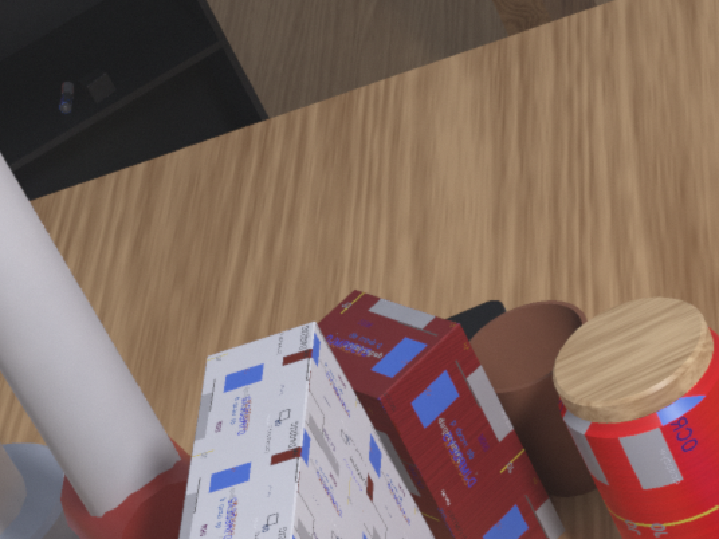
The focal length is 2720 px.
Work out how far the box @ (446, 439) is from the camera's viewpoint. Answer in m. approx. 1.44 m
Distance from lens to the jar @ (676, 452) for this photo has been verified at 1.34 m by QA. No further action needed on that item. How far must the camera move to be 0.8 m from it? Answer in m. 0.54 m
